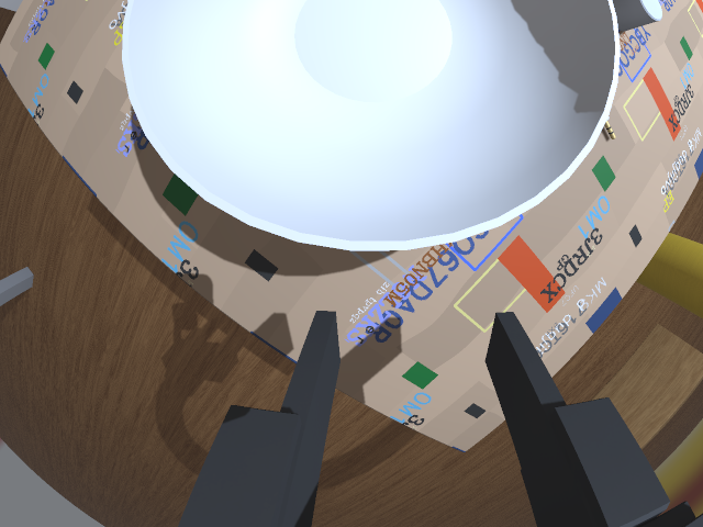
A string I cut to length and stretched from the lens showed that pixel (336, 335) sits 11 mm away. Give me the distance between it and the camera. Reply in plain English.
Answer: I think there's been a mix-up: it looks like 11 cm, not 11 mm.
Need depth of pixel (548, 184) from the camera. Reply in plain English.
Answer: Pixel (548, 184) sits about 8.8 cm away.
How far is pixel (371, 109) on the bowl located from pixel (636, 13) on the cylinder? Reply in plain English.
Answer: About 17.9 cm.
